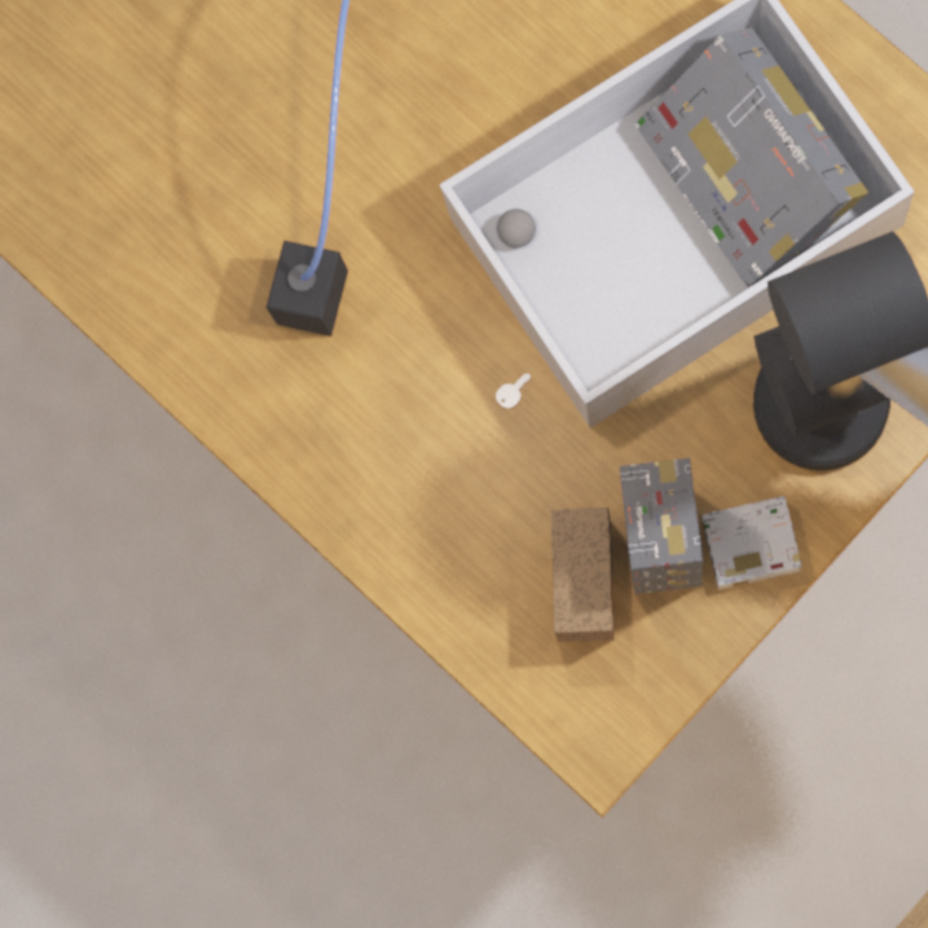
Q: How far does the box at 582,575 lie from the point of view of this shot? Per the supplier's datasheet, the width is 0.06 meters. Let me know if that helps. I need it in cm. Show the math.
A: Physical span = 6.0 cm (as stated)
Endpoints: (554, 575), (613, 573)
Span in pixels = √((613 - 554)² + (575 - 573)²) = 59 px
Focal length ≈ 2660 px
Distance = focal length · physical span / span in pixels = 2660 · 6.0 / 59 = 270.5 cm
